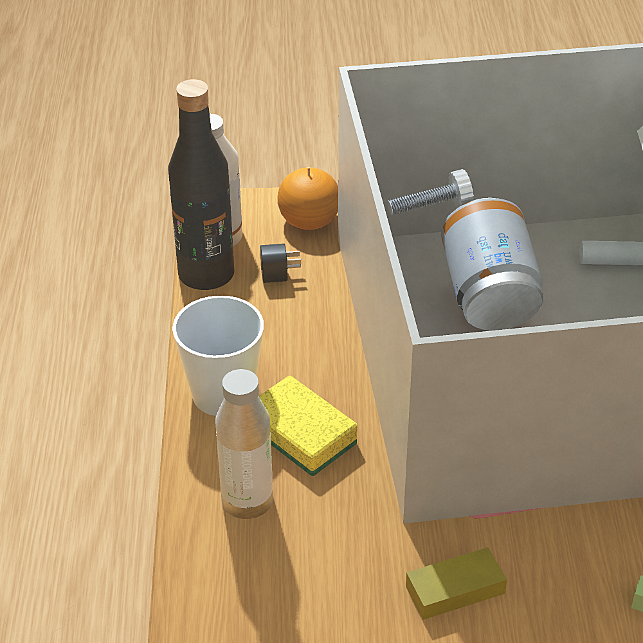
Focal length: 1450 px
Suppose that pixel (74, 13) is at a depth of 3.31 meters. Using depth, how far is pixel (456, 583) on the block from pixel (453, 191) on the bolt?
Approx. 0.37 meters.
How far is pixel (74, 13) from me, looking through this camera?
3.31 meters.
